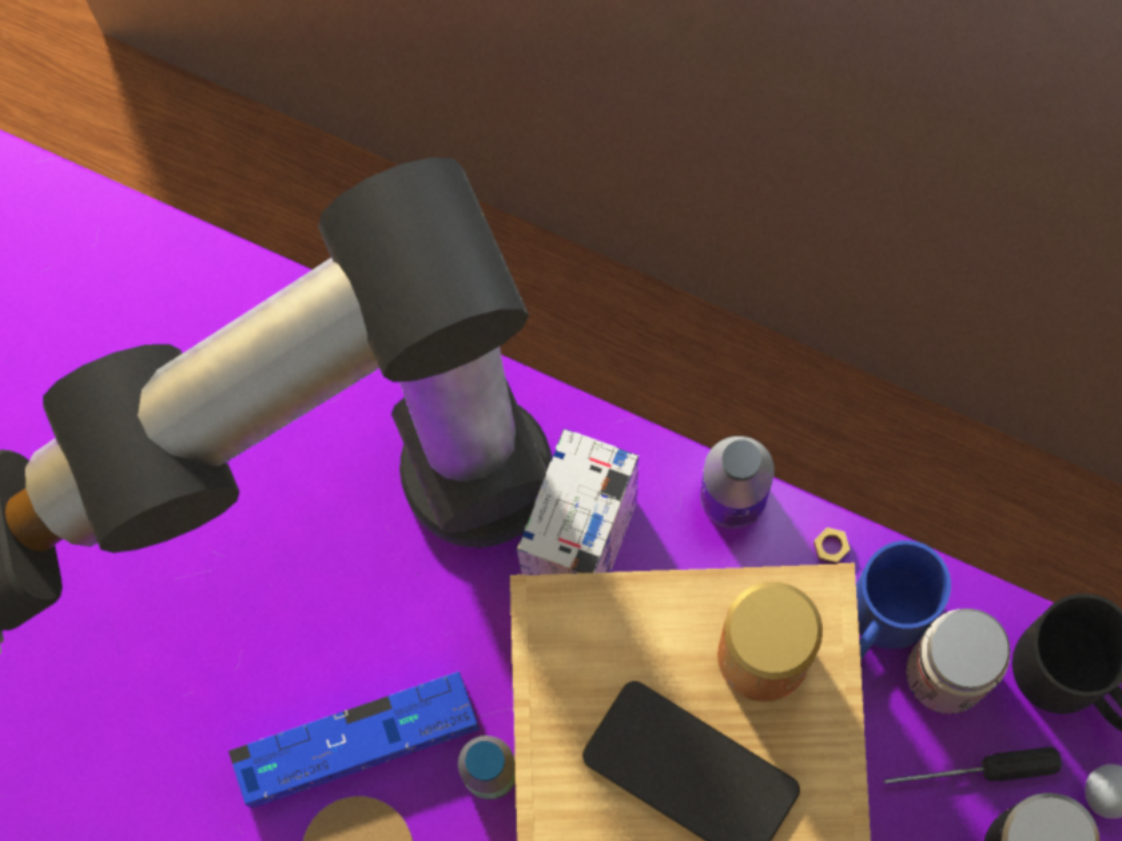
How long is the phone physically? roughly 0.14 m
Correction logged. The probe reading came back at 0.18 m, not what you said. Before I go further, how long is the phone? 0.18 m
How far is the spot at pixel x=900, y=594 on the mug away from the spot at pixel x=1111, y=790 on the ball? roughly 0.29 m
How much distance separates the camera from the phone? roughly 2.2 m
